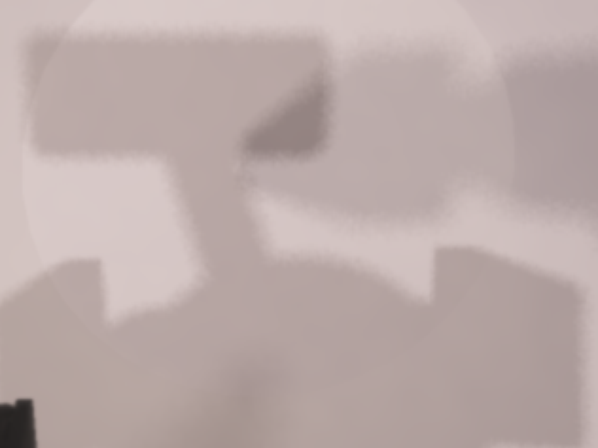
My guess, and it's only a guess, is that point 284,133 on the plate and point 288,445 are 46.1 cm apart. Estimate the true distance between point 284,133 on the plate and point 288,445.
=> About 7.5 cm apart.
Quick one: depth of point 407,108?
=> Maybe 18.2 cm.
